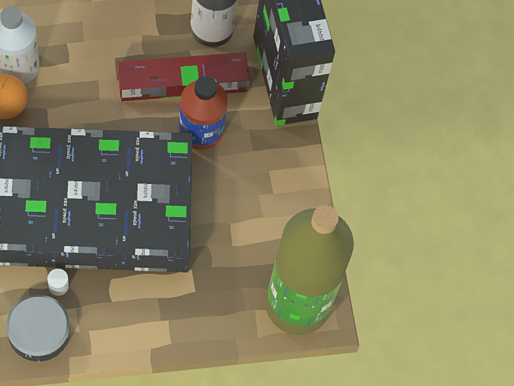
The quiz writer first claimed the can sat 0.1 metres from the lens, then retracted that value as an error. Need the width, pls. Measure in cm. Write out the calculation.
Depth ≈ 199.9 cm
Edges: (6, 328), (70, 328)
Size in pixels = 70 − 6 = 64 px
Focal length ≈ 1500 px
Real size = depth × size in pixels ÷ focal length = 199.9 × 64 ÷ 1500 = 8.5 cm
